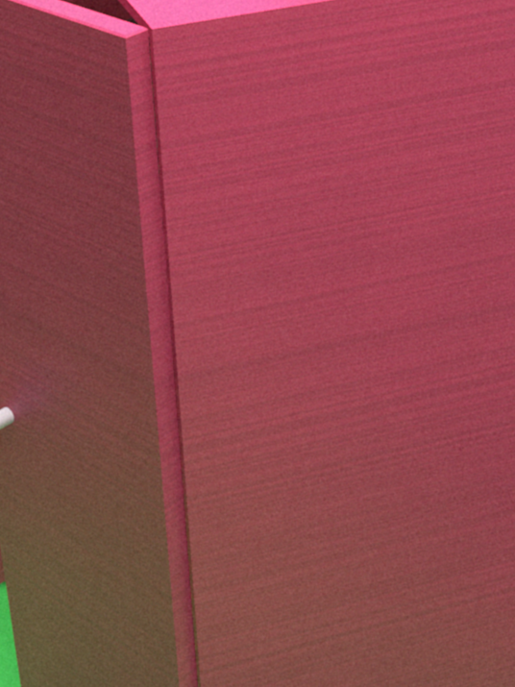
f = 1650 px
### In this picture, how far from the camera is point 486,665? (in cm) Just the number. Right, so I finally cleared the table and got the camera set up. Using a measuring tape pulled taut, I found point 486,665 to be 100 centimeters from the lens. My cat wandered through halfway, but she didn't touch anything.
100

